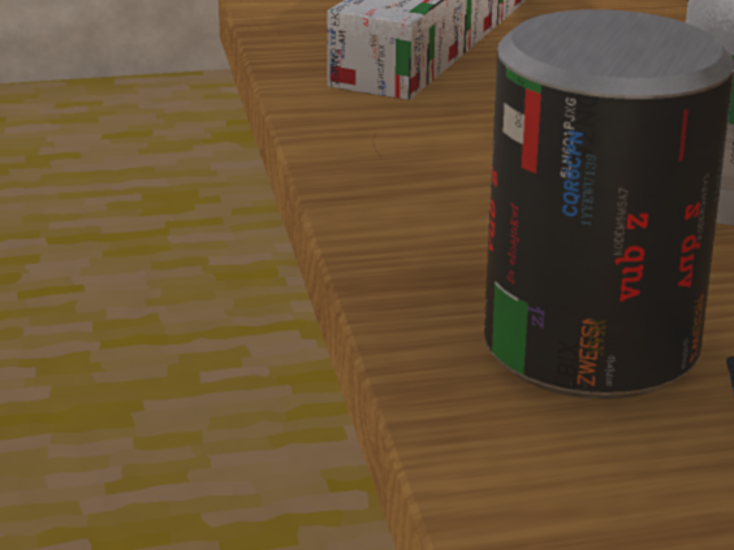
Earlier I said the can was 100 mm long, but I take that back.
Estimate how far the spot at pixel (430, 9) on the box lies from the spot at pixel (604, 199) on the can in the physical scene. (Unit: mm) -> About 296 mm.
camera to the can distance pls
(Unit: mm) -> About 454 mm.
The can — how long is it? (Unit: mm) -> About 126 mm.
